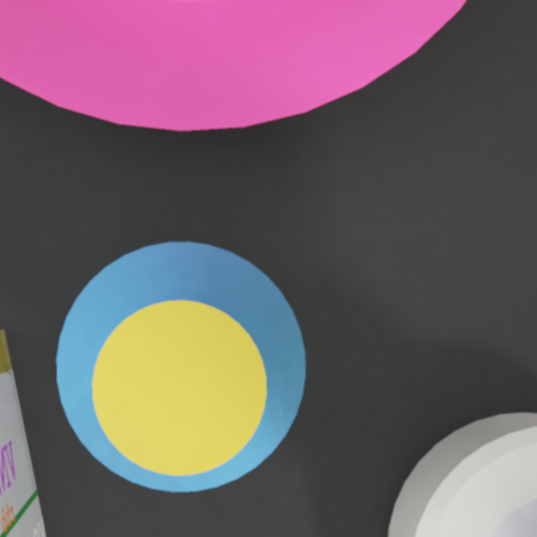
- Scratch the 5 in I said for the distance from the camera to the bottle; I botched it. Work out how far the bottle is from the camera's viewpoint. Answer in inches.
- 5.4 in
